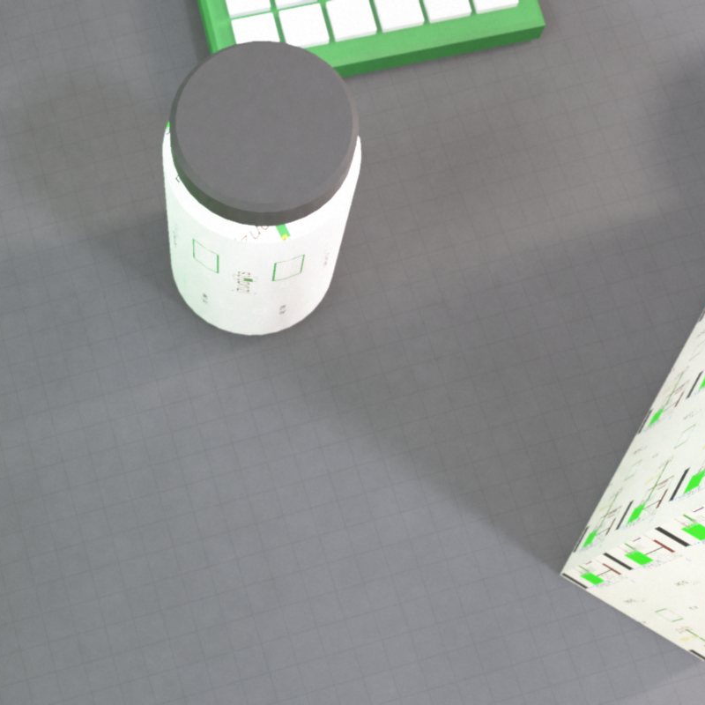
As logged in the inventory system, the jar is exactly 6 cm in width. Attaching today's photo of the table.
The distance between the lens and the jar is 40 cm.
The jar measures 6 cm across.
